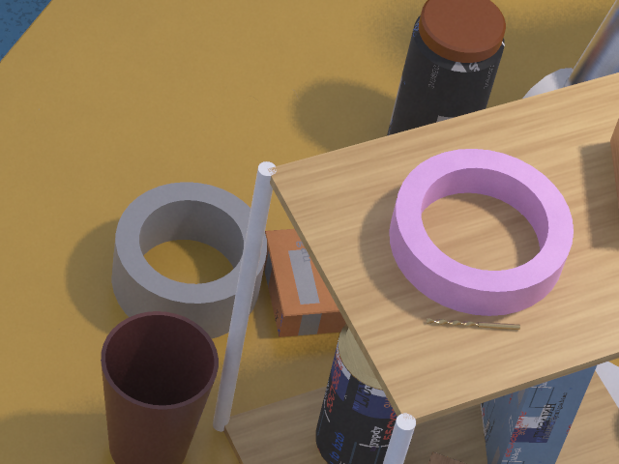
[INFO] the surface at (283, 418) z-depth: 150 cm
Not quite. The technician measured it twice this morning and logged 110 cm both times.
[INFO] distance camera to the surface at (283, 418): 110 cm
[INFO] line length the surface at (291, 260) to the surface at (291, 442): 11 cm
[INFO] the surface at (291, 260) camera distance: 114 cm
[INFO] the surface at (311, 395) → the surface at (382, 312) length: 23 cm
